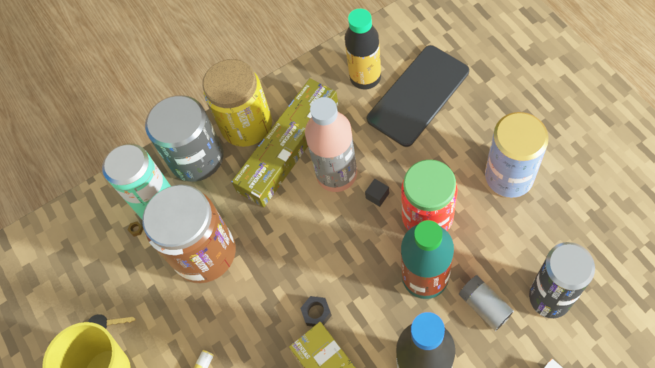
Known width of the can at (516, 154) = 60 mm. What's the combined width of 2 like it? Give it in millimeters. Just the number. 120
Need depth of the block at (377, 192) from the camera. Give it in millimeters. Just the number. 931
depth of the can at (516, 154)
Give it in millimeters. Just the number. 850
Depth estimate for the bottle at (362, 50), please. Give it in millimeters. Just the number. 948
